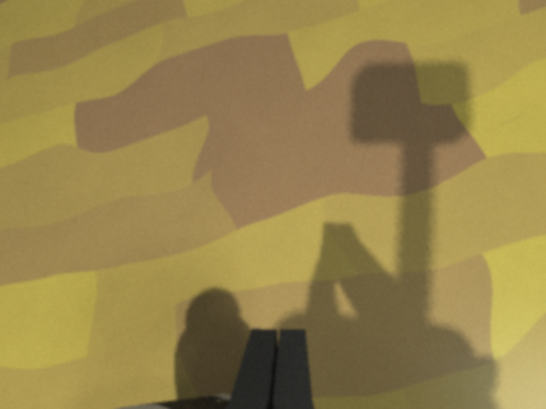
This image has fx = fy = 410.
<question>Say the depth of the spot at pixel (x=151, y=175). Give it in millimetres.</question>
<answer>295 mm</answer>
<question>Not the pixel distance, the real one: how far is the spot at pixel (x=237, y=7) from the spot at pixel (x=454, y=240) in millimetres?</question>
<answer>244 mm</answer>
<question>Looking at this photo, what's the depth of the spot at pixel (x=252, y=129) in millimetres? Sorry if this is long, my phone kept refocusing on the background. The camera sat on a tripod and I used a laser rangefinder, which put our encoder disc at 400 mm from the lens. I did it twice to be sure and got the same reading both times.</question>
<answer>285 mm</answer>
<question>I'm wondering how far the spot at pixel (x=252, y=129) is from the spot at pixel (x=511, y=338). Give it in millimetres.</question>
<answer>197 mm</answer>
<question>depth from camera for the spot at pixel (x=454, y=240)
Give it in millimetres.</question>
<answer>218 mm</answer>
